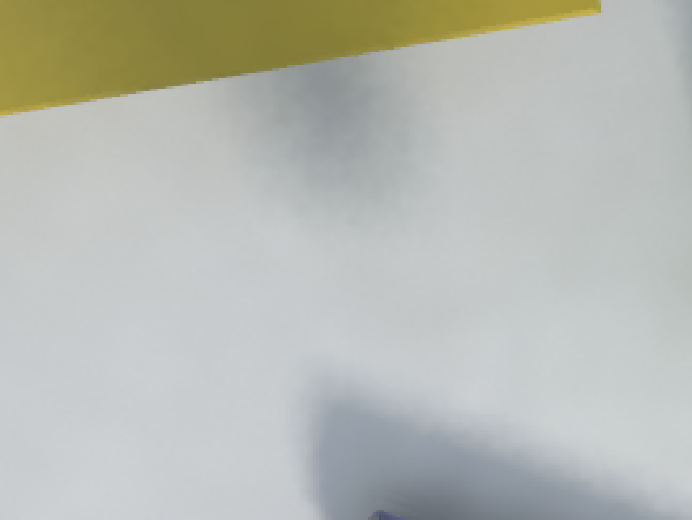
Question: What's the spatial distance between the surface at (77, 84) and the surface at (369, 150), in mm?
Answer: 51 millimetres.

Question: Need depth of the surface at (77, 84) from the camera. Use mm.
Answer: 145 millimetres.

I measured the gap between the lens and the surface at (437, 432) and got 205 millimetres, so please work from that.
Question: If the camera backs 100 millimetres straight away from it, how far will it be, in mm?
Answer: 305 millimetres.

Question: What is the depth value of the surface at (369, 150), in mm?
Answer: 189 millimetres.

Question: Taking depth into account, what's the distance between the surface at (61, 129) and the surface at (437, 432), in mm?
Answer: 59 millimetres.

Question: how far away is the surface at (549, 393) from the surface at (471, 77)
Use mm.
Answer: 42 millimetres.

